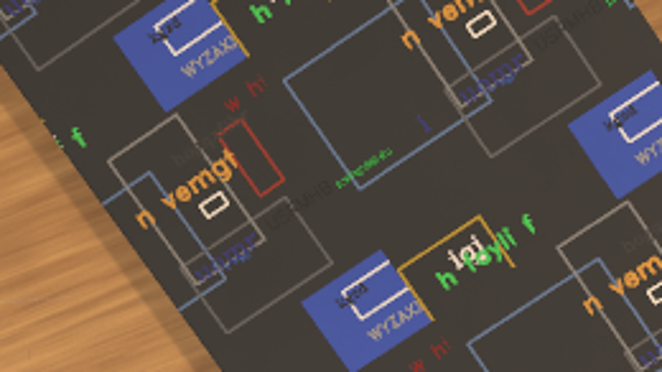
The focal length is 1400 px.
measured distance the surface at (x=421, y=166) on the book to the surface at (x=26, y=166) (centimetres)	10.8
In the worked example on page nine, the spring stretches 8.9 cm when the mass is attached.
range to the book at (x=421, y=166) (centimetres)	36.4
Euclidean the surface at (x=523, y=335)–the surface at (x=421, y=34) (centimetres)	8.4
